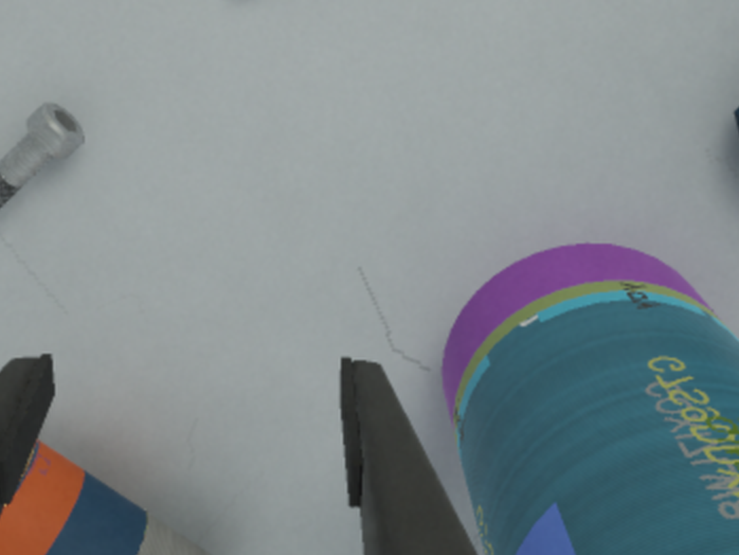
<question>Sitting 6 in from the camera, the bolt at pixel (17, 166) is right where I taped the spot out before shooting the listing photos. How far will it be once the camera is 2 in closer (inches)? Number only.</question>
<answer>4</answer>
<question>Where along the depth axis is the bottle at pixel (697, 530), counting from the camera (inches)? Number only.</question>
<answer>4.3</answer>
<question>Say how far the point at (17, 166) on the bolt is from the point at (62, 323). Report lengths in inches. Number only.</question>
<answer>1.4</answer>
